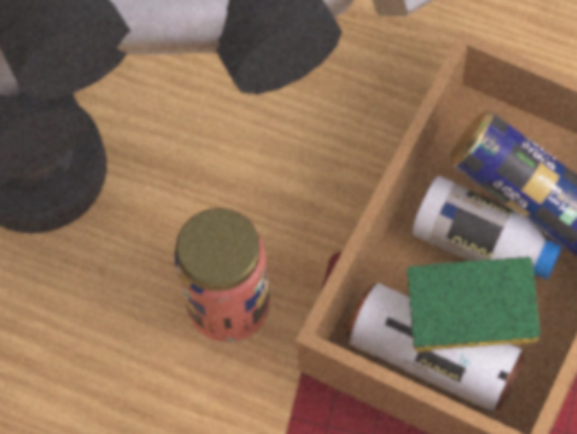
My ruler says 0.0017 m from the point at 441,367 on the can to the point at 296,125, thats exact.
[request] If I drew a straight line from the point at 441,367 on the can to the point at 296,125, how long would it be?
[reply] Roughly 0.26 m. The 0.0017 m figure must have the wrong number or unit.
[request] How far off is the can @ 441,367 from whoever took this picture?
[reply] 1.35 m.
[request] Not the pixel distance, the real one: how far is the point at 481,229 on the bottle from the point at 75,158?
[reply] 0.34 m.
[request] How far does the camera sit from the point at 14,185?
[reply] 1.42 m.
